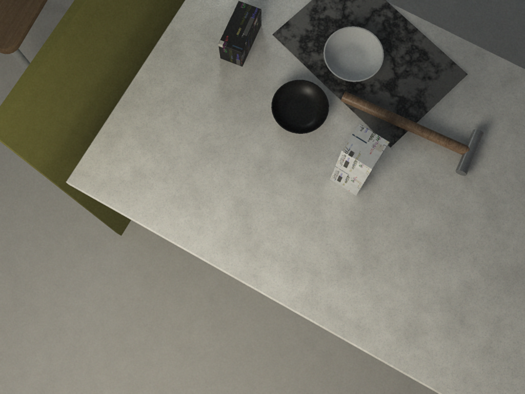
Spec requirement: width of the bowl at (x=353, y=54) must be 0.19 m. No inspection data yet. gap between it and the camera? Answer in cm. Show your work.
Real size ≈ 14.4 cm
Opposite edges: (323, 54), (383, 54)
Size in the image = 383 − 323 = 60 px
Focal length ≈ 630 px
Distance = focal length × real size ÷ size in the image = 630 × 14.4 ÷ 60 = 151.2 cm
